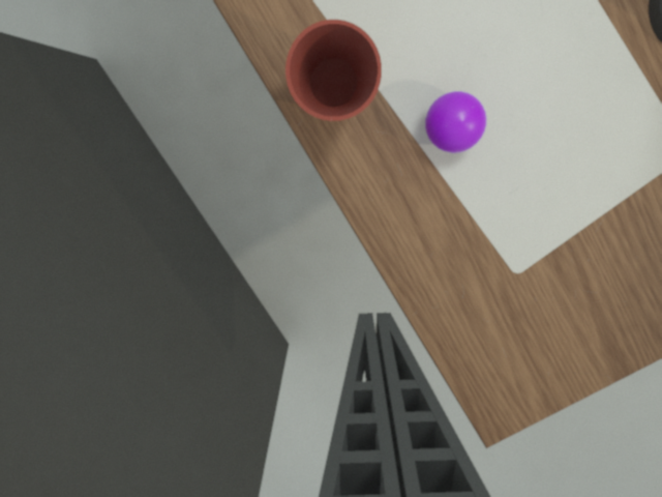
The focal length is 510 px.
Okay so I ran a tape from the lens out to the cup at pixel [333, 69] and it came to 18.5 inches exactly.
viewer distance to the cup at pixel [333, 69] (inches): 18.5
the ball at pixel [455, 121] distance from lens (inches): 17
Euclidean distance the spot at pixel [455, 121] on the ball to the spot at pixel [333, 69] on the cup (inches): 4.9
